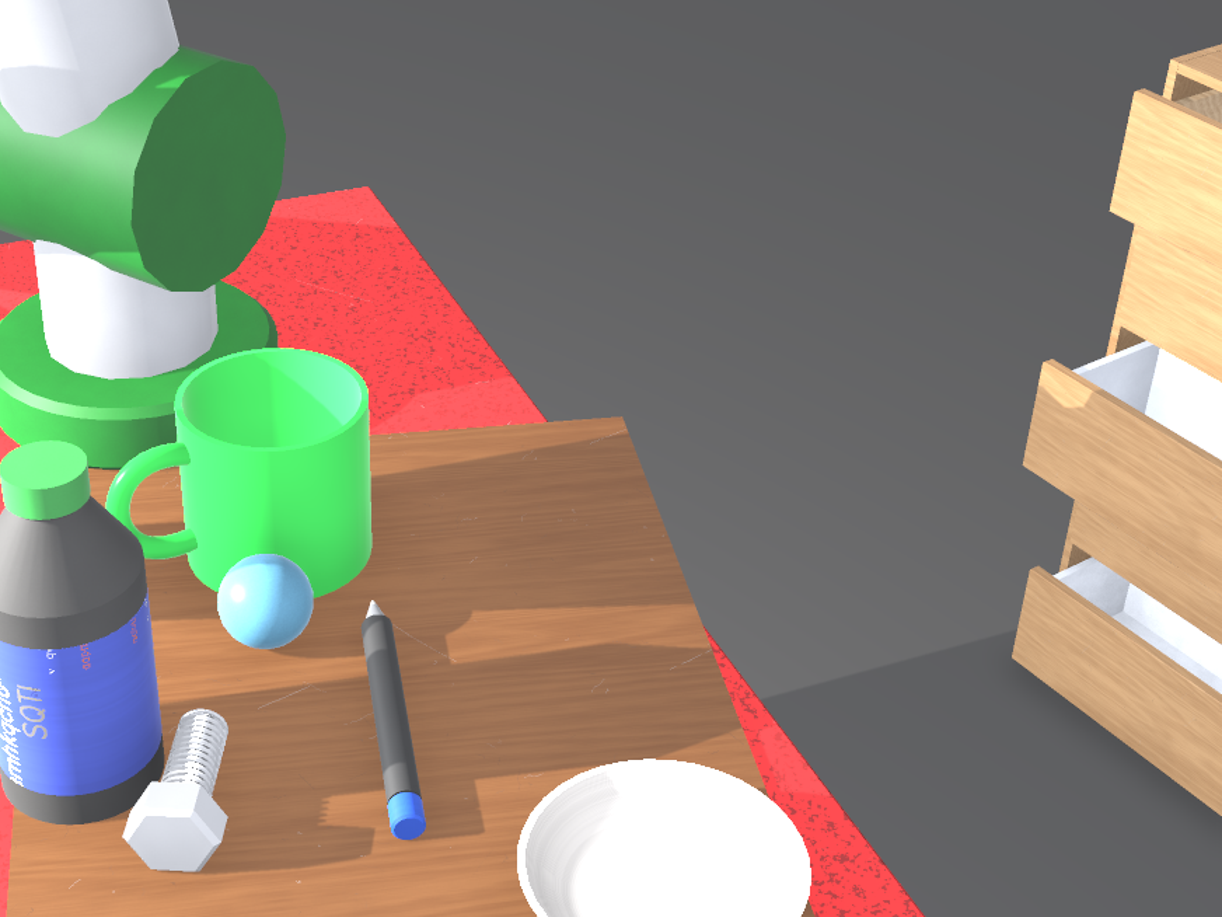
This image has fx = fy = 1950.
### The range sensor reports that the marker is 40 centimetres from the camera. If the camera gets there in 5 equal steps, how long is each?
8 centimetres

